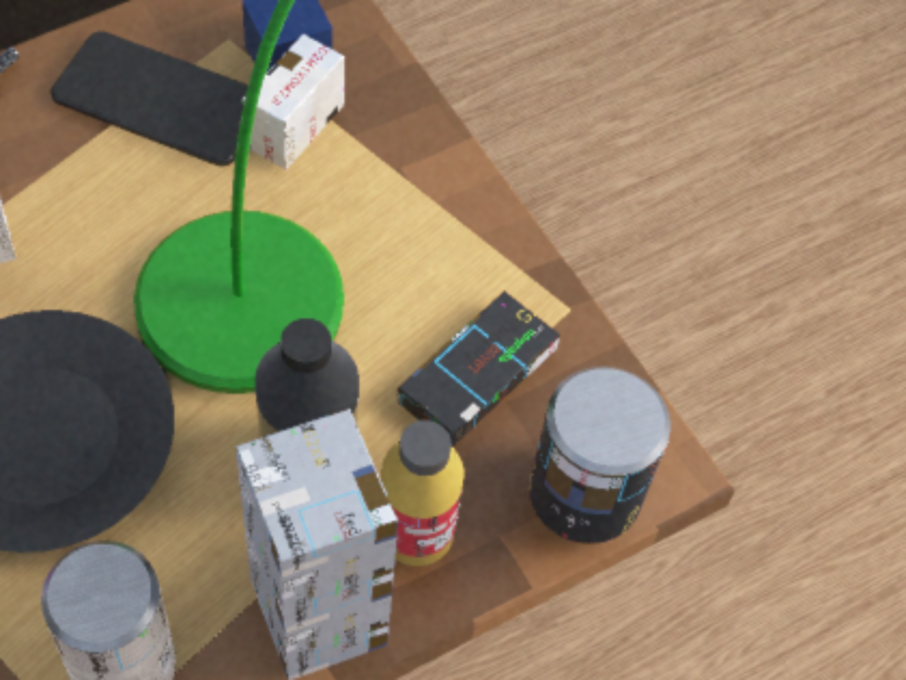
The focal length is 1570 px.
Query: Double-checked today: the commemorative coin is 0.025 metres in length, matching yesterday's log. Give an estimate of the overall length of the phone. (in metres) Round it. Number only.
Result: 0.15
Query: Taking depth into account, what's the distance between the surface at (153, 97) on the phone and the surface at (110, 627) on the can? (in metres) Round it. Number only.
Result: 0.48
